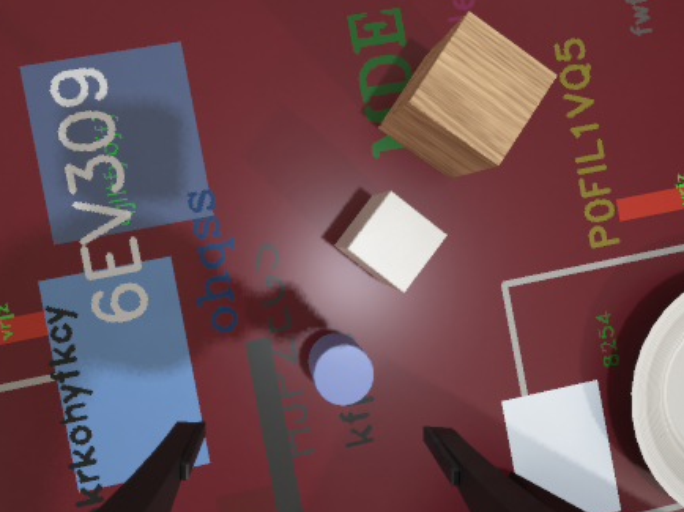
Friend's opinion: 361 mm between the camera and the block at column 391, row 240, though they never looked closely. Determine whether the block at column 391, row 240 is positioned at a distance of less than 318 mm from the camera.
yes
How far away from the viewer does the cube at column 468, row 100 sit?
around 191 mm
